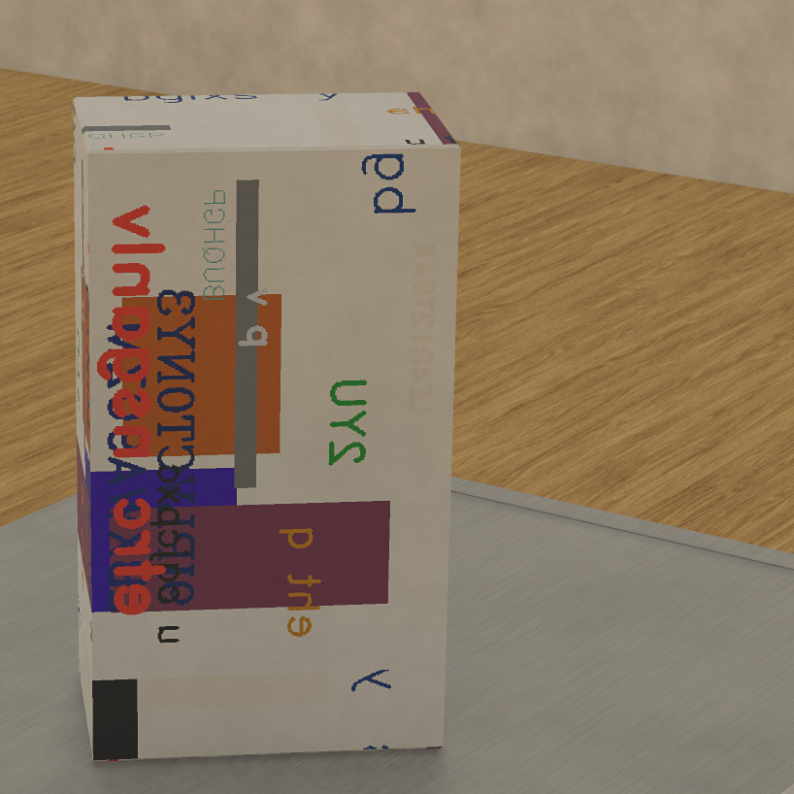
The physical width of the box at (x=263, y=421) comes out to 9.8 cm.
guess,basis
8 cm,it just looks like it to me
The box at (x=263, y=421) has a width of 9.8 cm.
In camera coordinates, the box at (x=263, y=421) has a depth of 81.5 cm.
